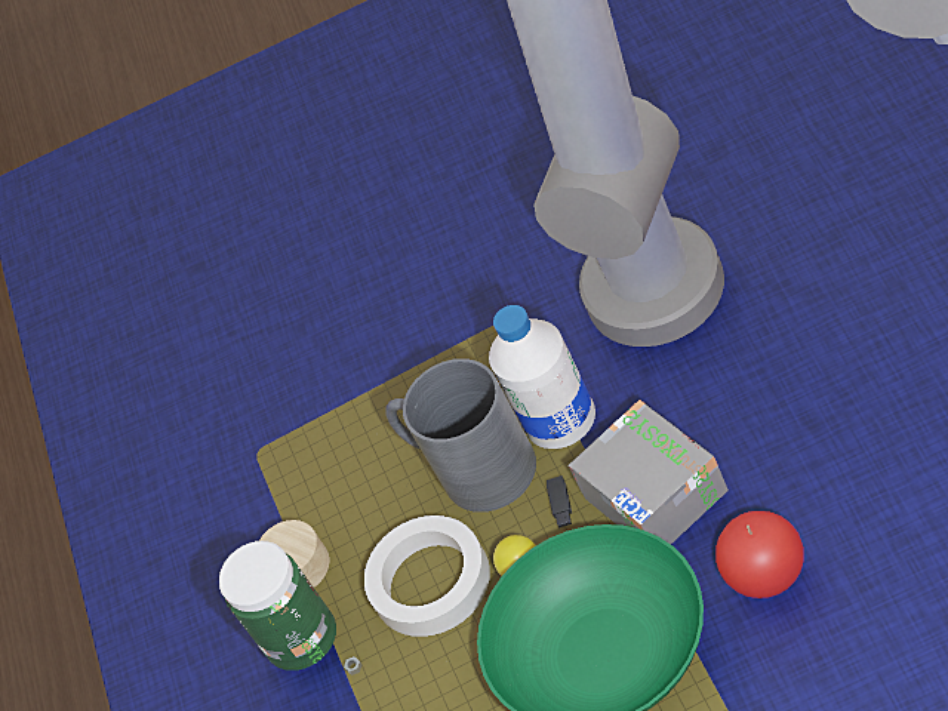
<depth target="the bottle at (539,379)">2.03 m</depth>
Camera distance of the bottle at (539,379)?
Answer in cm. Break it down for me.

Depth = 203.0 cm (your figure)
Answer: 203.0 cm
